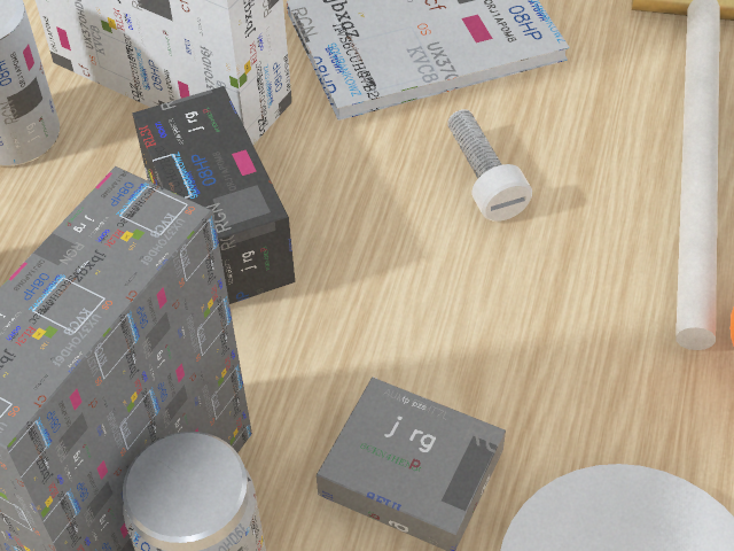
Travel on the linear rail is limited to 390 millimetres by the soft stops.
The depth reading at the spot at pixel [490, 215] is 865 millimetres.
